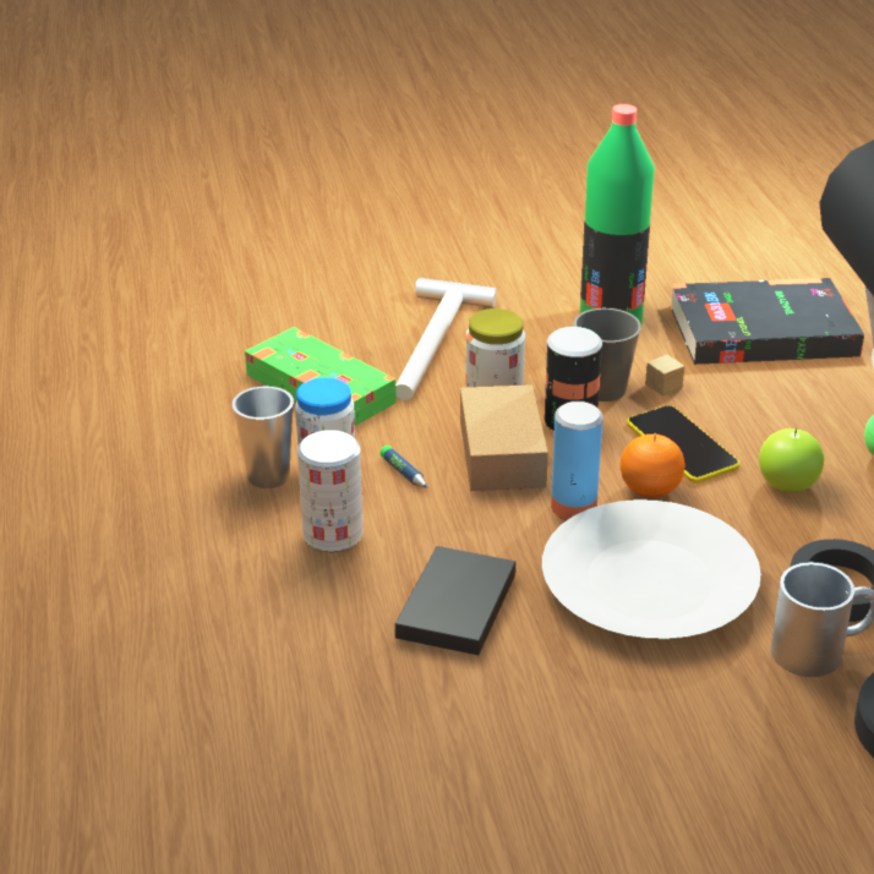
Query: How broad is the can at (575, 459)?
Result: 0.05 metres
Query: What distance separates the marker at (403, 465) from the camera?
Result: 1.83 metres
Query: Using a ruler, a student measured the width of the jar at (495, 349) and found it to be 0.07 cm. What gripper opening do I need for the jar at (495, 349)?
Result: It looks closer to 0.07 metres, so I'd double-check that 0.07 cm.
